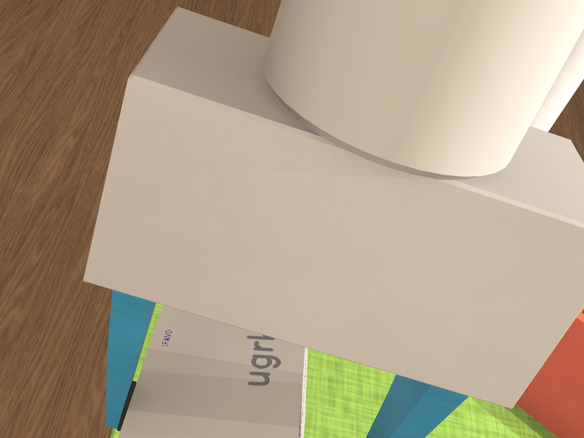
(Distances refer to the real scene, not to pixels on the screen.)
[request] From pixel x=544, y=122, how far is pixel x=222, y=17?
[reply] 2426 millimetres
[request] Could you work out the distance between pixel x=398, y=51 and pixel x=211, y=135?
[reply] 47 millimetres
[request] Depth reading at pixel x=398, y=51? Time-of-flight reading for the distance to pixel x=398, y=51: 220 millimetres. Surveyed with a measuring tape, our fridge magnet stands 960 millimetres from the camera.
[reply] 220 millimetres
